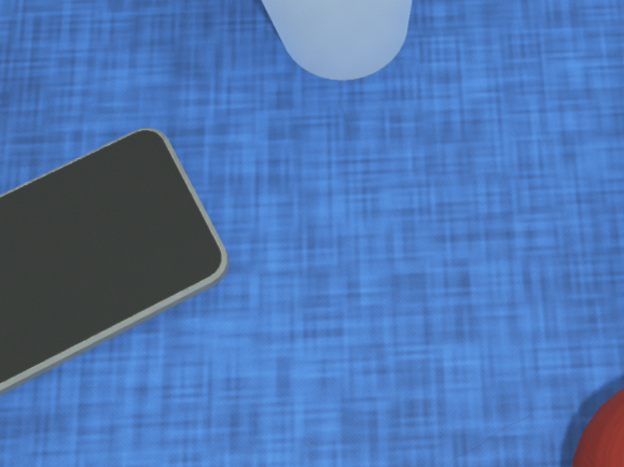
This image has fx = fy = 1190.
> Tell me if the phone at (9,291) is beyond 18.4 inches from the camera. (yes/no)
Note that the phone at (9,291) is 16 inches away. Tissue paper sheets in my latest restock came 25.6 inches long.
no
